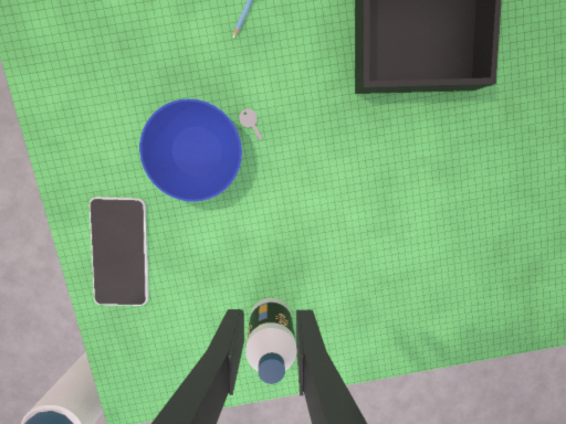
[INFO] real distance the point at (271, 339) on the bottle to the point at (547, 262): 42.8 centimeters.
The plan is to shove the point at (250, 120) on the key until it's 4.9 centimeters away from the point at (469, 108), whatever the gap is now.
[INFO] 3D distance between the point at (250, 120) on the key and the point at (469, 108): 29.9 centimeters.
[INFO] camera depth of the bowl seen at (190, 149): 44.5 centimeters.
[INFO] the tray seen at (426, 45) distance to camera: 43.8 centimeters.
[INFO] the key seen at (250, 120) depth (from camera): 44.3 centimeters.
